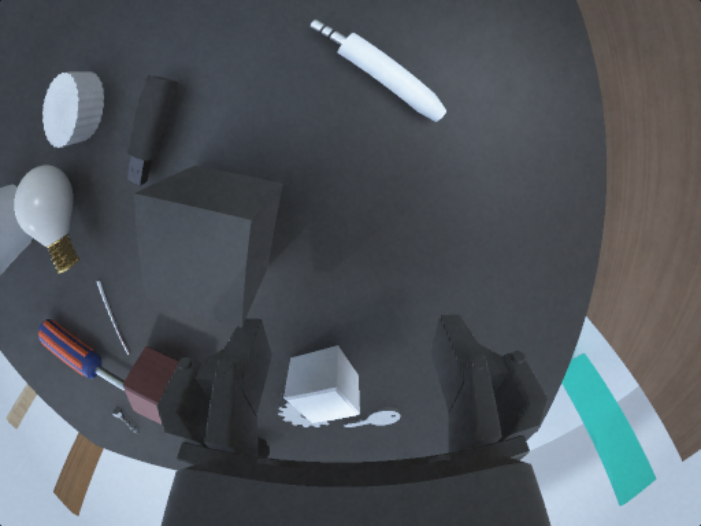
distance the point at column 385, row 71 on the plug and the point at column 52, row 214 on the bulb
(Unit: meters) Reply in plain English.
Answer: Looks like 0.159 m.
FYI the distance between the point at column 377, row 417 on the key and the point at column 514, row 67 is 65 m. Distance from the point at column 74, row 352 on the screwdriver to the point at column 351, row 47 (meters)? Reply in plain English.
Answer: 0.286 m or so.
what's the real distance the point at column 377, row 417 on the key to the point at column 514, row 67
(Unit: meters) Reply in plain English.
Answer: Roughly 0.224 m. The 65 m figure must have the wrong number or unit.
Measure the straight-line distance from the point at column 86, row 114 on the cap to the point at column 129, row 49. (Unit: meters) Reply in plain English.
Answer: approx 0.033 m
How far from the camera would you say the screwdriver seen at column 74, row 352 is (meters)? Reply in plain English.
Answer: That's 0.137 m.
